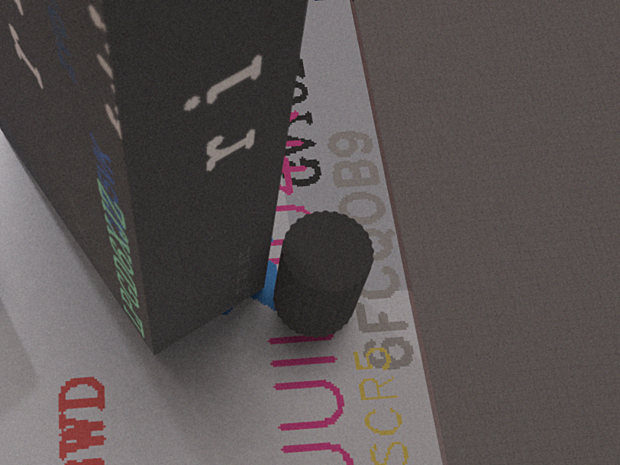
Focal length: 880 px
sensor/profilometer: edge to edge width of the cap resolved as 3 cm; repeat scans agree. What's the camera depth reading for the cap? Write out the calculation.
Physical size = 3.0 cm (your figure)
Opposite edges: (279, 258), (362, 288)
Size in the image = √((362 − 279)² + (288 − 258)²) = 88 px
Distance from the camera = focal length × physical size / size in the image = 880 × 3.0 / 88 = 30.0 cm
